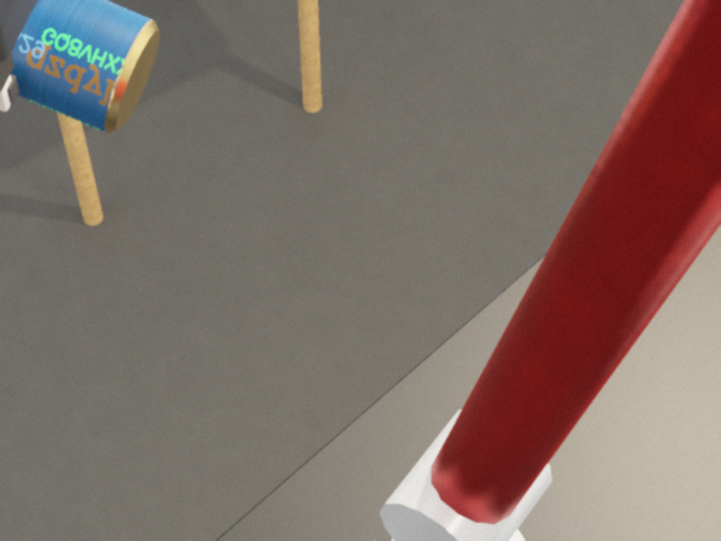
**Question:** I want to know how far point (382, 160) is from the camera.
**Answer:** 236 cm

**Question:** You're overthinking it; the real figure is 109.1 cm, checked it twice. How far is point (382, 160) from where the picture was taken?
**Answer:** 109.1 cm

